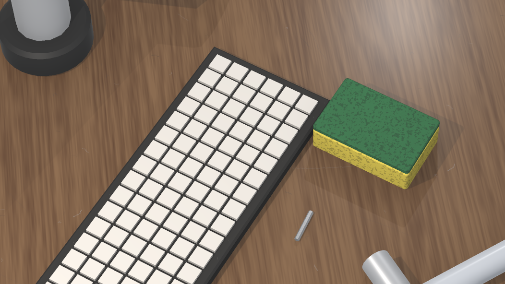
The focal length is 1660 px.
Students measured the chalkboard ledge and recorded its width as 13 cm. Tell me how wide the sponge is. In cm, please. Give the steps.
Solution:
Distance from the camera: about 153.6 cm
Edge pixels: (359, 167), (392, 98)
Span in the image = sqrt((392 - 359)^2 + (167 - 98)^2) = 76 px
Physical span = distance from the camera * span in the image / focal length = 153.6 * 76 / 1660 = 7.0 cm
